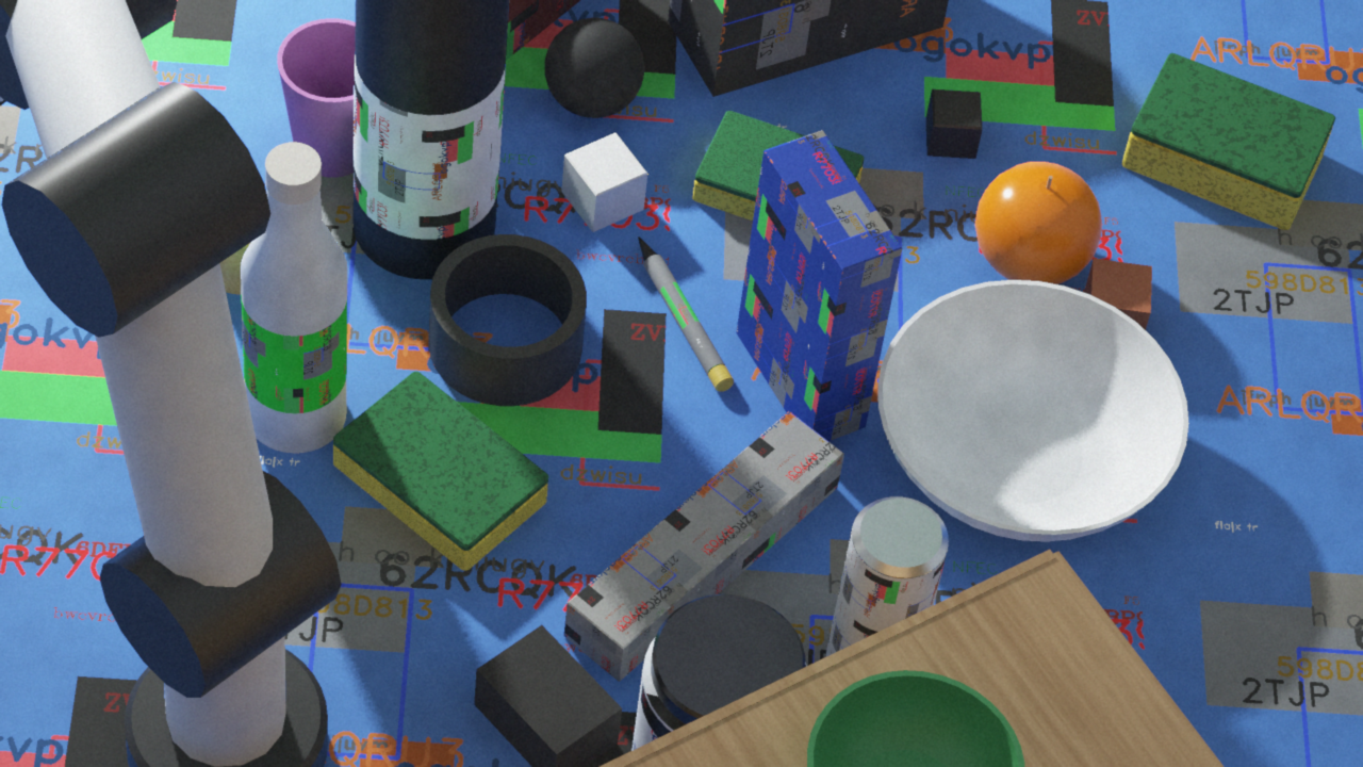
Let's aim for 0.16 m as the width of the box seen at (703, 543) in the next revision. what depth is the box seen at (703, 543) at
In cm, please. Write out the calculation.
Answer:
Actual size ≈ 5.2 cm
Endpoints: (674, 511), (733, 578)
Size in pixels = √((733 − 674)² + (578 − 511)²) = 89 px
Focal length ≈ 3640 px
Distance = focal length × actual size / size in pixels = 3640 × 5.2 / 89 = 212.7 cm
